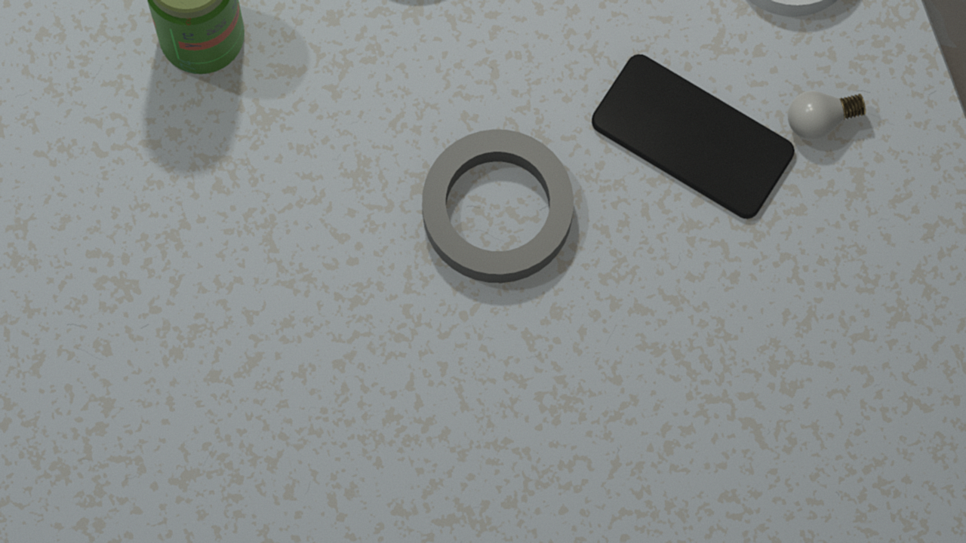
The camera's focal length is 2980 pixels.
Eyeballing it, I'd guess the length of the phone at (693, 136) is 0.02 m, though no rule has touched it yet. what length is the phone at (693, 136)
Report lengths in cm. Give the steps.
Distance from the camera: about 219.6 cm
Edges: (611, 87), (775, 185)
Apparent span = sqrt((775 - 611)^2 + (185 - 87)^2) = 191 px
Physical span = distance from the camera * apparent span / focal length = 219.6 * 191 / 2980 = 14.1 cm
